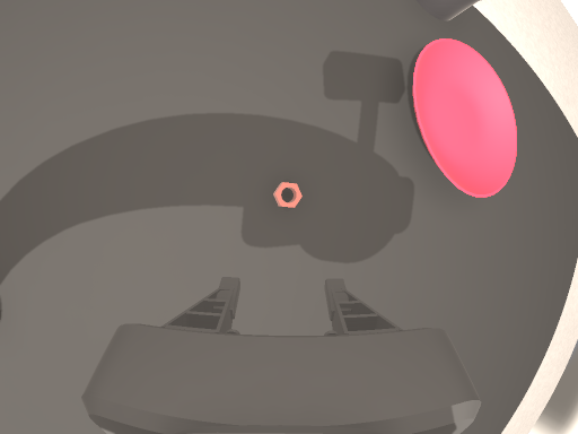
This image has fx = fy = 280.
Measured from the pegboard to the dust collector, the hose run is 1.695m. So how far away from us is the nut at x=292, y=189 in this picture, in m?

I'd say 0.227m.

